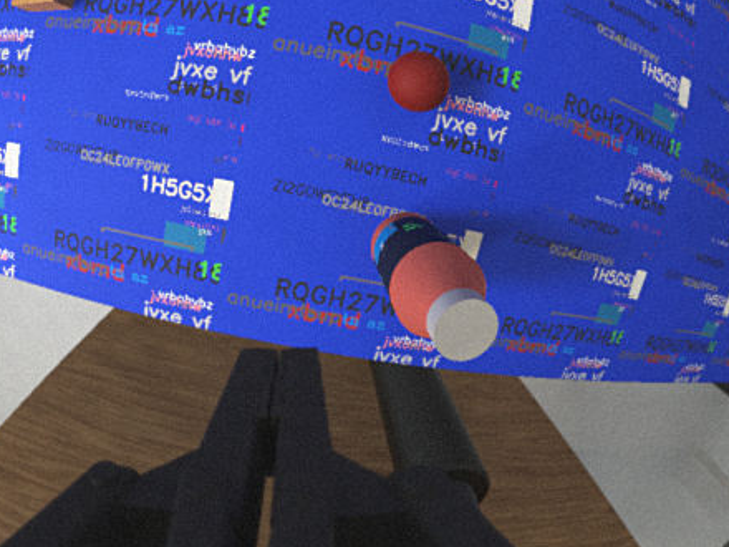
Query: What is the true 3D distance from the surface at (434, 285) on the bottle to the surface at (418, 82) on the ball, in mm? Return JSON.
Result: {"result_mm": 122}
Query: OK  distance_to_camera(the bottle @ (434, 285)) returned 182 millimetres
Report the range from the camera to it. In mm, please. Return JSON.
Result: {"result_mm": 182}
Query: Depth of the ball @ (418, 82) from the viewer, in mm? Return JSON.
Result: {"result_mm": 214}
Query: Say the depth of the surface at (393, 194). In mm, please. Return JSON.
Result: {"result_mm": 271}
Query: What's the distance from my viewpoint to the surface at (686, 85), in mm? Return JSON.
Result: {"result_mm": 267}
